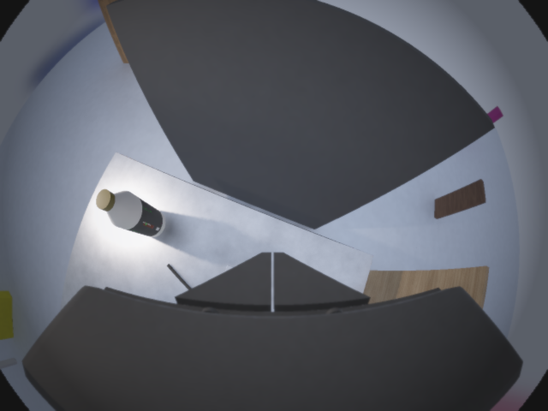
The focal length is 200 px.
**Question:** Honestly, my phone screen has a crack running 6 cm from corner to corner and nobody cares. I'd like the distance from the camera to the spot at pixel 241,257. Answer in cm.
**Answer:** approximately 38 cm

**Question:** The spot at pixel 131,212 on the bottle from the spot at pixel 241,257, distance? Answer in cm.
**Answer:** approximately 22 cm

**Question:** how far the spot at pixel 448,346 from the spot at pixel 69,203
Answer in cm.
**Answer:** approximately 174 cm

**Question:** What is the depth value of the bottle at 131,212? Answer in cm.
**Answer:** approximately 25 cm

